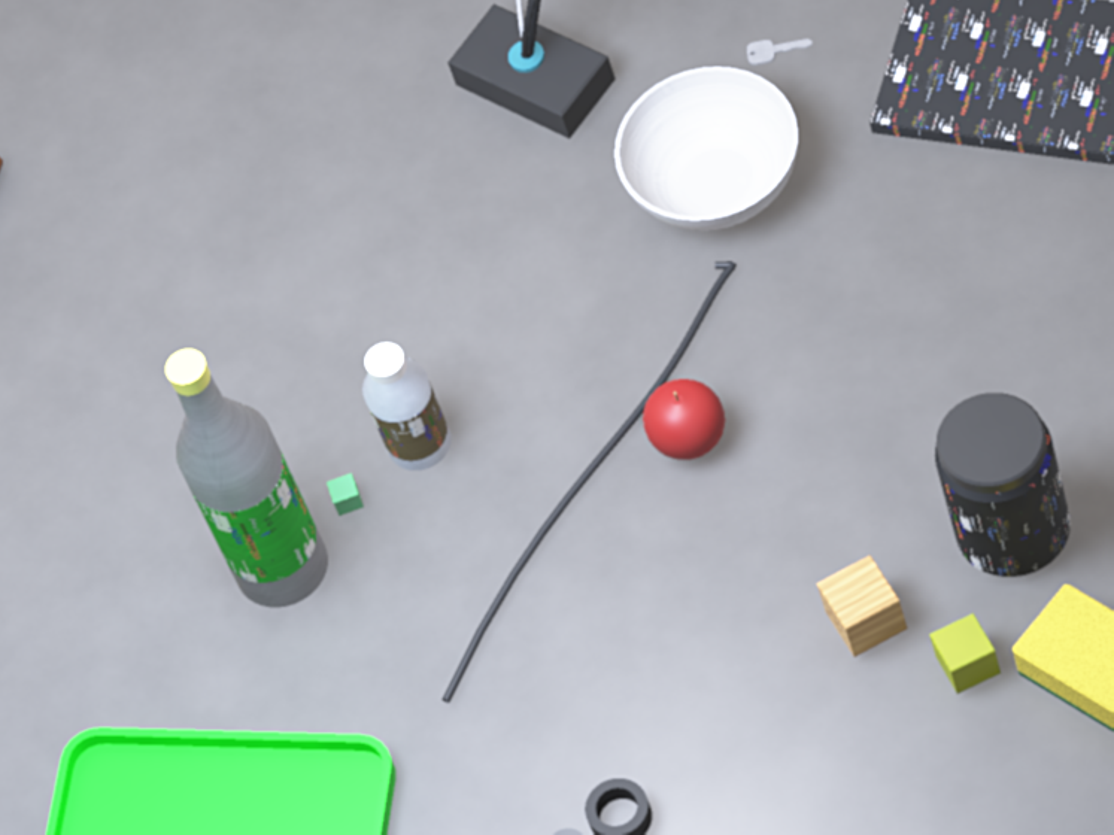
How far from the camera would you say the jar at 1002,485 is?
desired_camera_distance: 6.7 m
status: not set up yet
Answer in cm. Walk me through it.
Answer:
Physical size ≈ 8.7 cm
Endpoints: (945, 497), (1059, 471)
Size in the image = √((1059 − 945)² + (497 − 471)²) = 117 px
Focal length ≈ 5120 px
Distance from the camera = focal length × physical size ÷ size in the image = 5120 × 8.7 ÷ 117 = 380.7 cm
